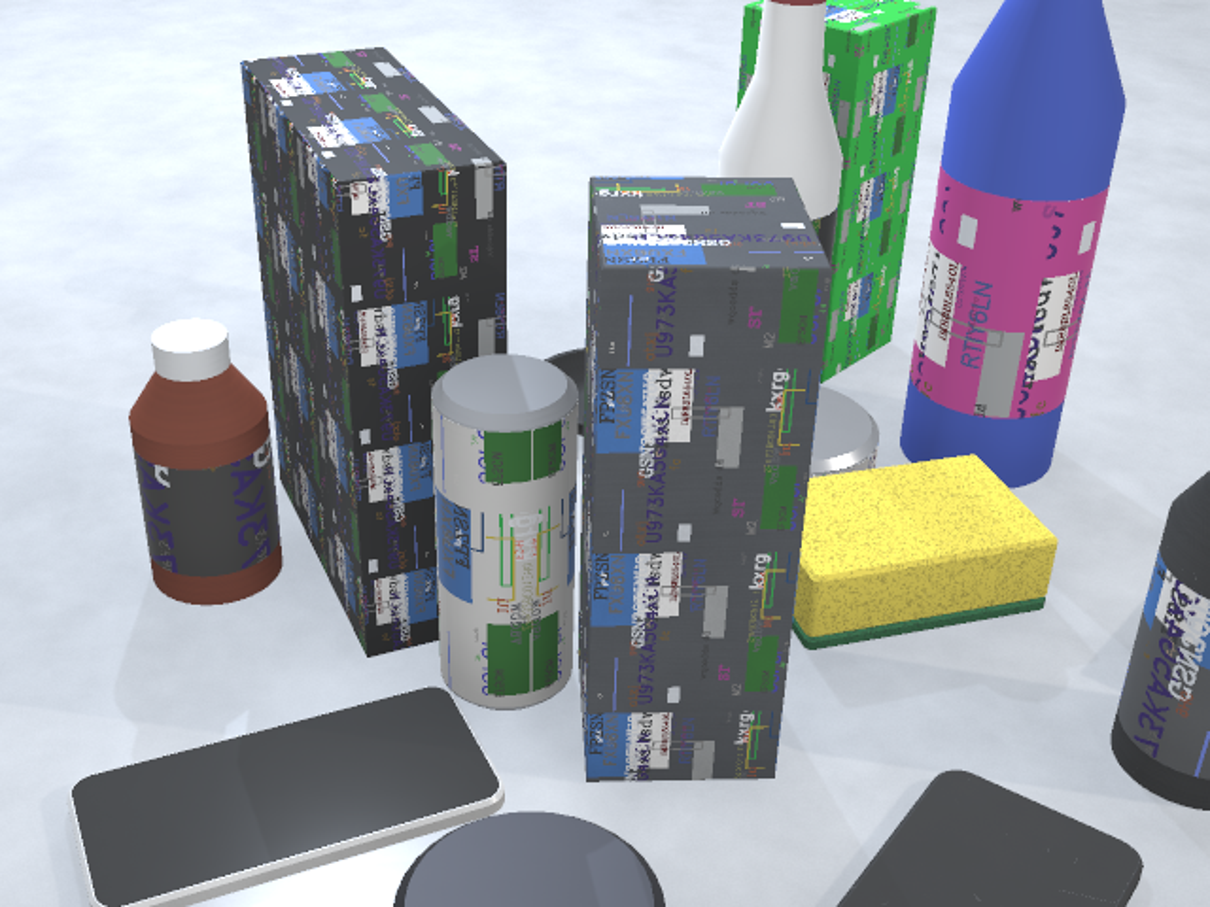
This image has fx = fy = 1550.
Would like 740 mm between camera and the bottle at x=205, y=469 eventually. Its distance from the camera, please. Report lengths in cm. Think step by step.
Real size: about 12.2 cm
Edges: (188, 319), (218, 603)
Size in pixels = sqrt((218 - 188)^2 + (603 - 319)^2) = 286 px
Distance = focal length * real size / size in pixels = 1550 * 12.2 / 286 = 66.1 cm
